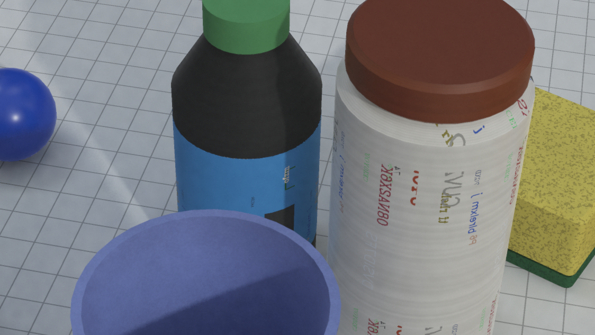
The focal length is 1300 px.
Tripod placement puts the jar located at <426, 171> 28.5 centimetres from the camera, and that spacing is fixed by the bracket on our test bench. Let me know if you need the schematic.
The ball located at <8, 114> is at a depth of 38.5 centimetres.
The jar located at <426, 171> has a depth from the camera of 28.5 centimetres.
